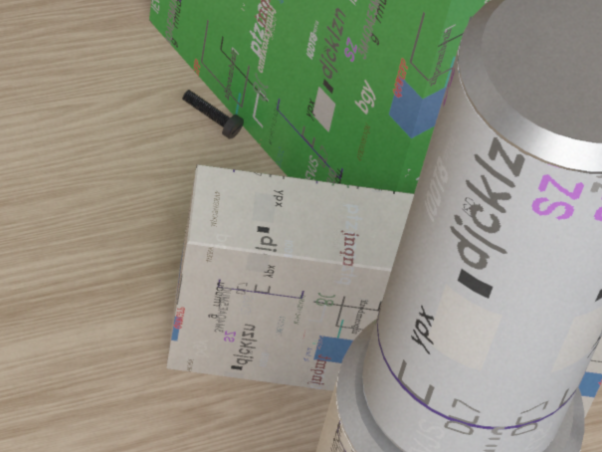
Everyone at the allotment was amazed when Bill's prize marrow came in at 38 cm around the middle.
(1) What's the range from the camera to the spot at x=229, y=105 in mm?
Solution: 956 mm
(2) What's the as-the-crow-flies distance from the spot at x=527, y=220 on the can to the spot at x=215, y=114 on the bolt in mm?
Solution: 511 mm
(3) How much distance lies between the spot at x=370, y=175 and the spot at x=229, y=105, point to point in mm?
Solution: 104 mm
